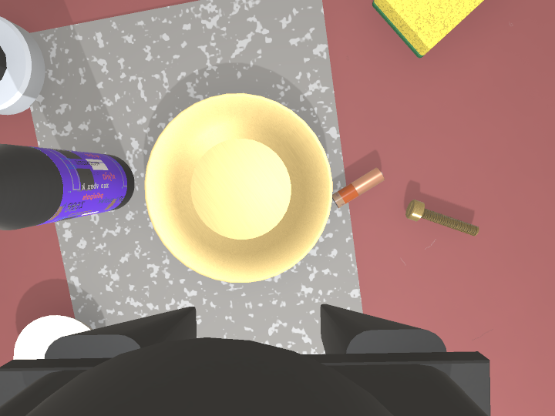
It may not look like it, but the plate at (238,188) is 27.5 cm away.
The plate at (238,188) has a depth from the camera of 27.5 cm.
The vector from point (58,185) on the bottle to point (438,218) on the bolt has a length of 26.1 cm.
